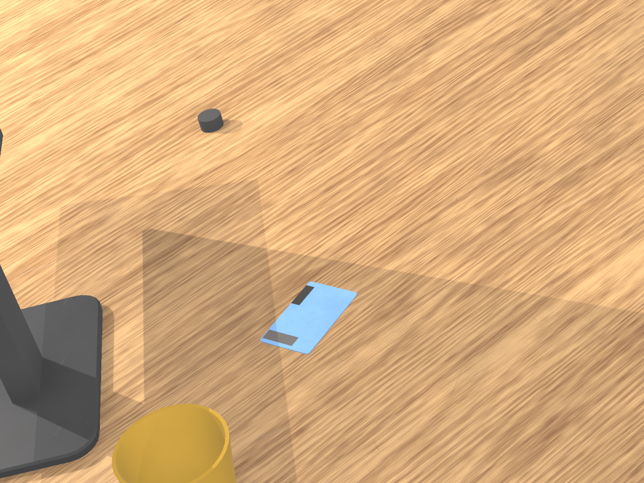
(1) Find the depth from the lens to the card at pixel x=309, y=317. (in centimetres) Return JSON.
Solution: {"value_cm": 128.5}
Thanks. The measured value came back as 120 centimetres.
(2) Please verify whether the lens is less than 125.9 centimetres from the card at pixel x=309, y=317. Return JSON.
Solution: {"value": true}
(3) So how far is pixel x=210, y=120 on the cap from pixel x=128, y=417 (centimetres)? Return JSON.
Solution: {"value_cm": 41.1}
